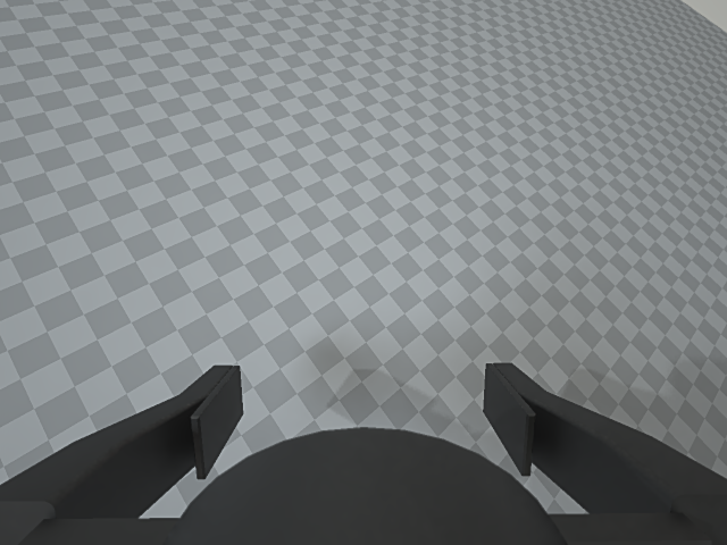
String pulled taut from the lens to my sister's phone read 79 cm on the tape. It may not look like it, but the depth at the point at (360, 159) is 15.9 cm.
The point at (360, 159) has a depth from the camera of 15.9 cm.
